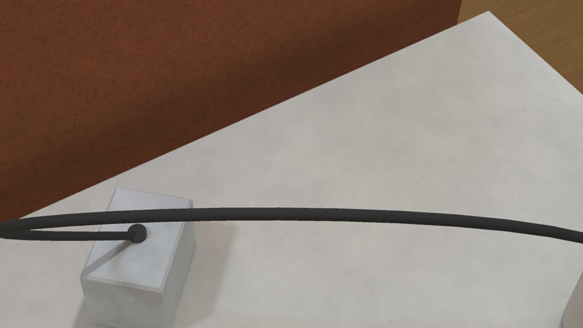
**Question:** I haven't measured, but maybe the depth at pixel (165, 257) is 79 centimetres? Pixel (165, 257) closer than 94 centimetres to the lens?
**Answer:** Yes.

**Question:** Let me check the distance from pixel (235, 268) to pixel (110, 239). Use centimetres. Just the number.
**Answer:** 12

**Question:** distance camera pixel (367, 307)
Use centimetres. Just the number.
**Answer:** 69

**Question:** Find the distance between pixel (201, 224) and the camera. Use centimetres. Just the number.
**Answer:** 73

